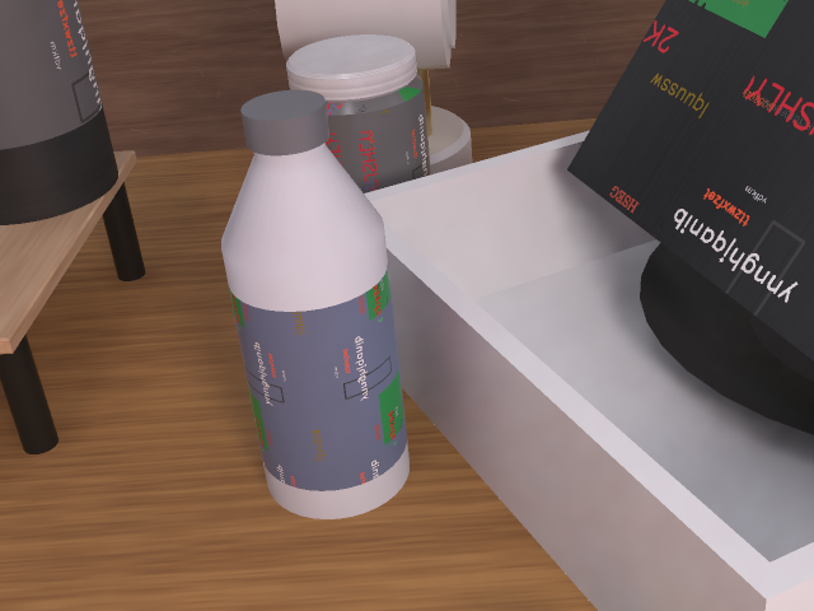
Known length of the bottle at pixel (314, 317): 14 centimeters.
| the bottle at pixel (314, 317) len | 14 centimeters |
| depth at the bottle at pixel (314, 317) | 32.4 centimeters |
